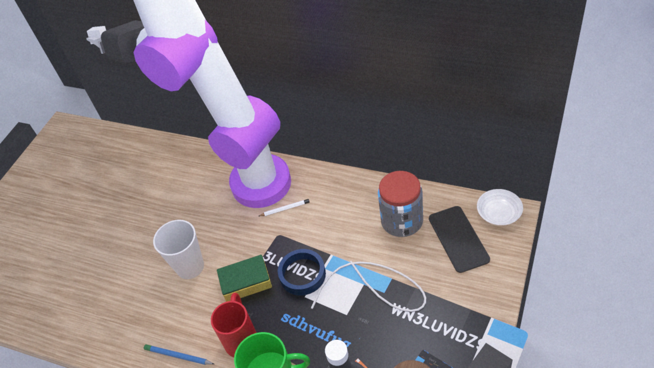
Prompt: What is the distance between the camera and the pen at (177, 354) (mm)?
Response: 1255

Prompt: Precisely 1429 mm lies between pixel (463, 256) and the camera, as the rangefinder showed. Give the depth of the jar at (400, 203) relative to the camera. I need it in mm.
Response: 1395

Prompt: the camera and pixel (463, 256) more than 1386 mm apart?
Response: yes

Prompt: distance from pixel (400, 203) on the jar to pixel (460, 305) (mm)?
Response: 241

